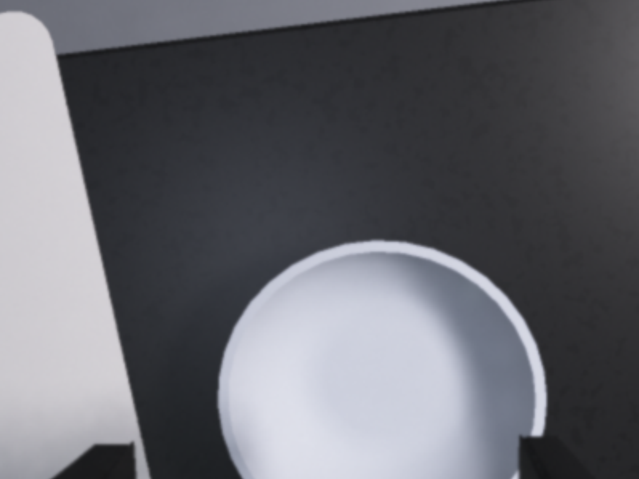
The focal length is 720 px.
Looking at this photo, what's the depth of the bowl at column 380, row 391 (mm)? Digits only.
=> 234
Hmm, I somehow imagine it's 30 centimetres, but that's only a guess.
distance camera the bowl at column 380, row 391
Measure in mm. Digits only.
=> 234
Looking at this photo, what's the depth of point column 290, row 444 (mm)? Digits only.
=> 233
